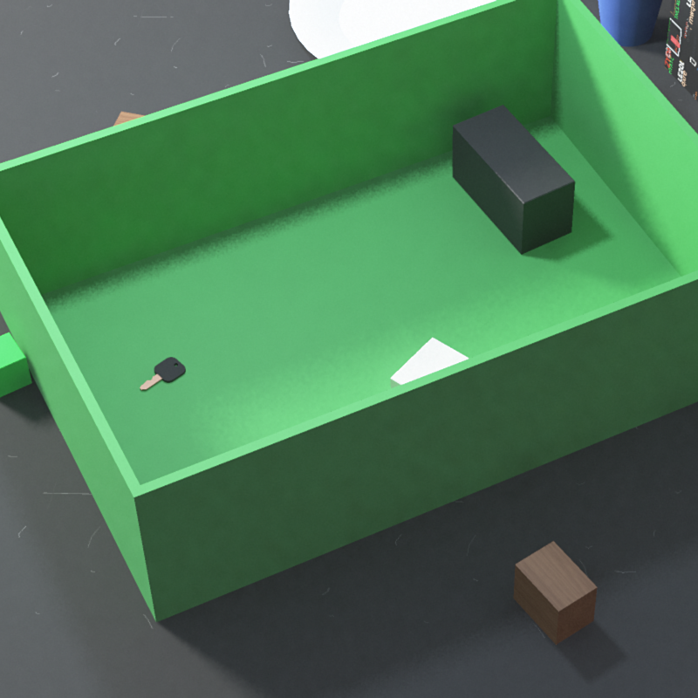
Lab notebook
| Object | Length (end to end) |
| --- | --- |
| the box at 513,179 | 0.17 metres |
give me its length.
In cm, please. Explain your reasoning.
True size ≈ 17.0 cm (your figure)
There's nothing to calculate: the length is 17.0 cm.
